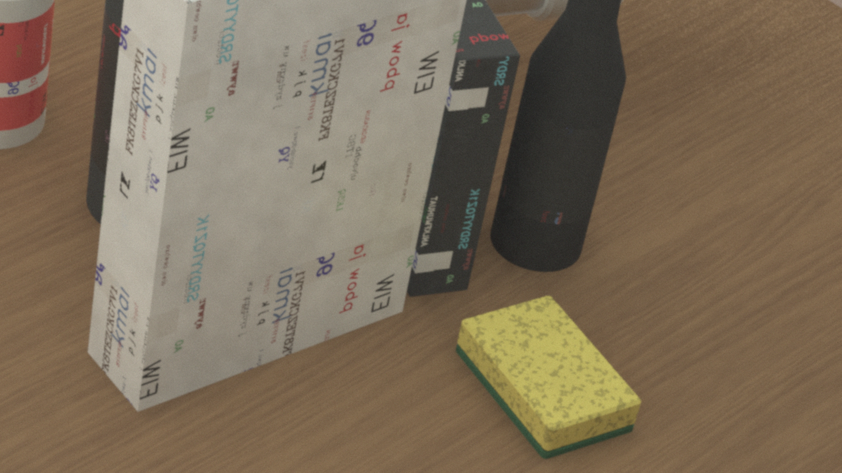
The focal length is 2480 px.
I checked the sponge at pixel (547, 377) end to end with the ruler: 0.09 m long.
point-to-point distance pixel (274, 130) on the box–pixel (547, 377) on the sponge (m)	0.21
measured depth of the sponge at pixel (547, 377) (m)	1.27
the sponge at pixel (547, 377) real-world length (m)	0.09
